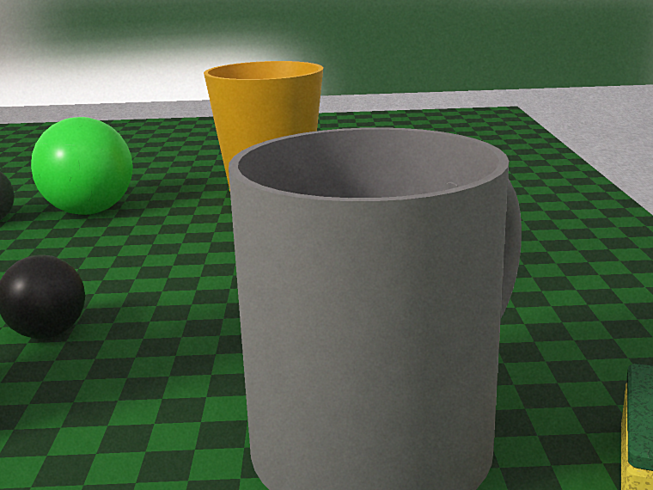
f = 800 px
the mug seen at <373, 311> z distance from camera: 9 in
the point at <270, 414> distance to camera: 10 in
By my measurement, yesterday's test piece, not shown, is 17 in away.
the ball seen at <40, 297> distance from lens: 14 in
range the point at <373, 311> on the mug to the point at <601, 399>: 6 in
